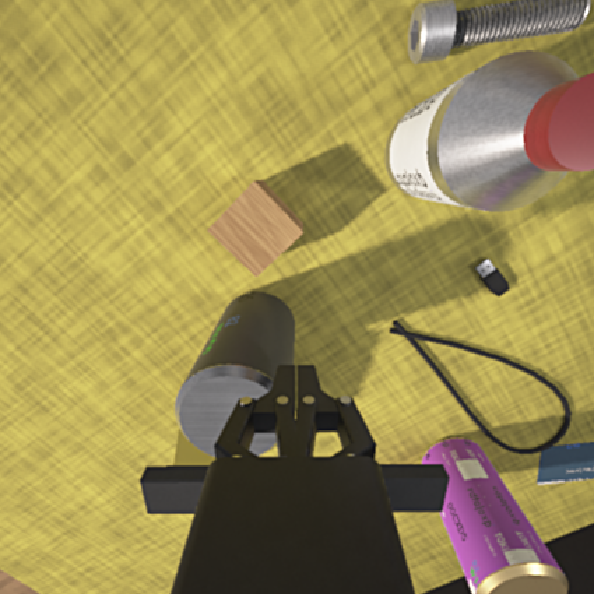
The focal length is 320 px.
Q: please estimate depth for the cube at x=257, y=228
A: 21.6 centimeters
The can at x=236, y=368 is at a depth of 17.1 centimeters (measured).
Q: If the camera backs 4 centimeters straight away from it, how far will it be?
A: 21.1 centimeters
